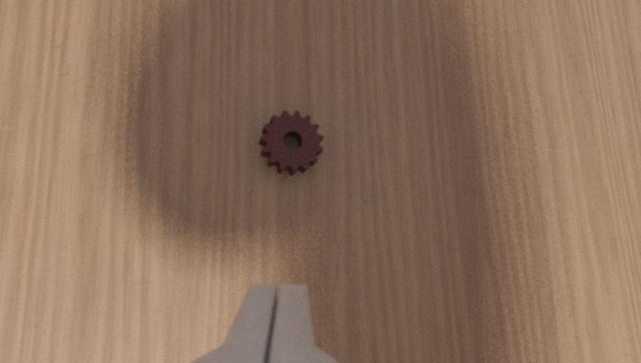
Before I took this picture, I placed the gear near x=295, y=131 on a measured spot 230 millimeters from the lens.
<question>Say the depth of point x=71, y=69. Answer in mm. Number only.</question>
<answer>217</answer>
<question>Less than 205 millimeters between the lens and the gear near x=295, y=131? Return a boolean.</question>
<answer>False</answer>
